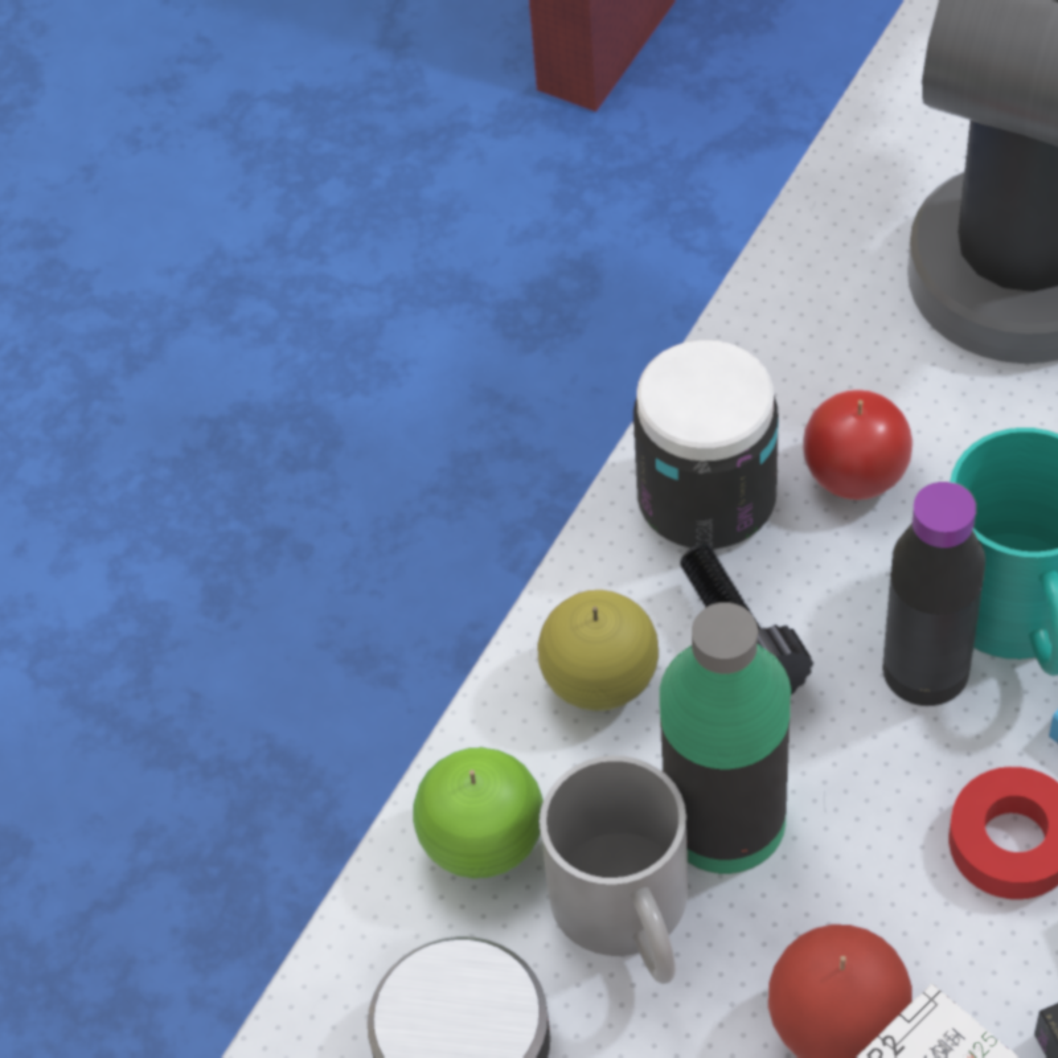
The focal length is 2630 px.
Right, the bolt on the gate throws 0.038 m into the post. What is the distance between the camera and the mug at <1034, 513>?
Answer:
1.41 m
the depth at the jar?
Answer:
1.35 m
